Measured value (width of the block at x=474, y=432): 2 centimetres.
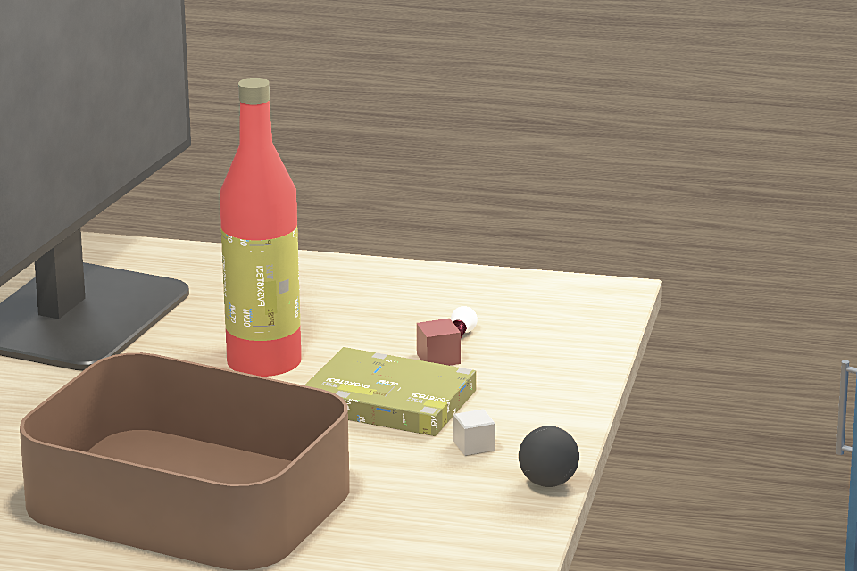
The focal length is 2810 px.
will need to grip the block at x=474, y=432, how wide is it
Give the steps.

Real size ≈ 2.0 cm (your figure)
There's nothing to calculate: the width is 2.0 cm.
